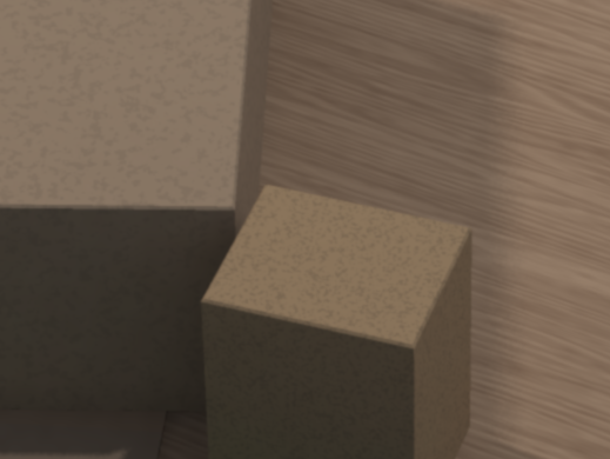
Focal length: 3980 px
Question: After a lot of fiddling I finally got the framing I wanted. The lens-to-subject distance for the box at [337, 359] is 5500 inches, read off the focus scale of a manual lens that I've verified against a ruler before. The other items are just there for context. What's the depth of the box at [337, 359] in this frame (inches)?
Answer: 5500 inches can't be right. It looks like about 46.2 inches.

